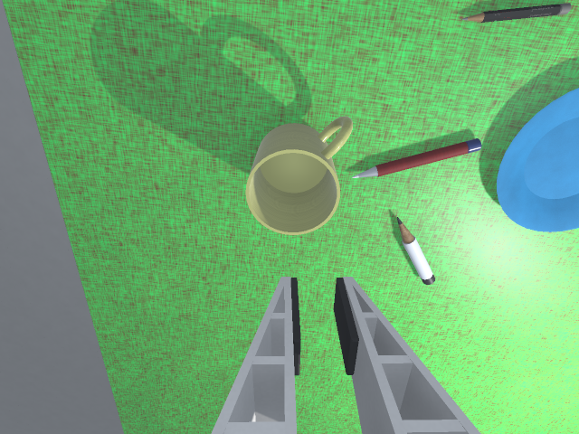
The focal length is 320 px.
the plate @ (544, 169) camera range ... 367 mm.
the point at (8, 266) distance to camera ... 1530 mm.
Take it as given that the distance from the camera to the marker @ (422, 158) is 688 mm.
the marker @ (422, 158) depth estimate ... 688 mm.
